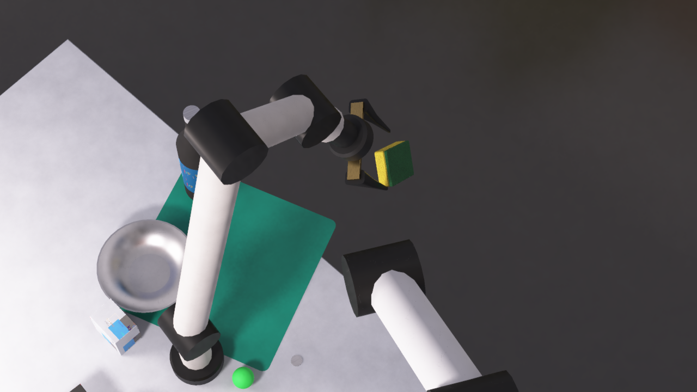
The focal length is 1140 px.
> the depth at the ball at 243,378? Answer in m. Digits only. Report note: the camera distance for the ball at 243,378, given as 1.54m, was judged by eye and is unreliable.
2.05
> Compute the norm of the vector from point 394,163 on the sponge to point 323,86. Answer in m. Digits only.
1.32
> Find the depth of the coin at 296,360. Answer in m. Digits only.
2.1
